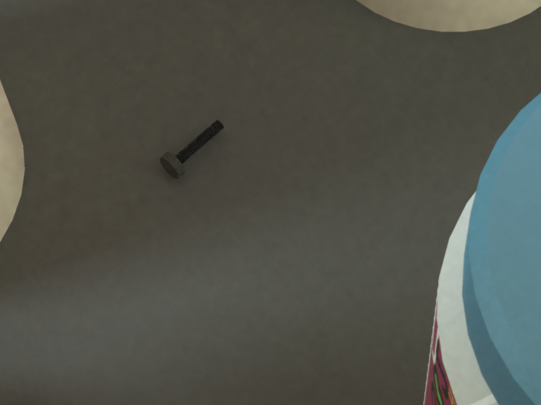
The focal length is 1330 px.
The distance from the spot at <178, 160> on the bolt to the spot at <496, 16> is 9.8 centimeters.
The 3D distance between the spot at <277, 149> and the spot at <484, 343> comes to 19.6 centimeters.
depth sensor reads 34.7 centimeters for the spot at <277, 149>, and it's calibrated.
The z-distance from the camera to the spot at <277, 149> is 34.7 centimeters.
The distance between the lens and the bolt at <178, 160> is 33.9 centimeters.
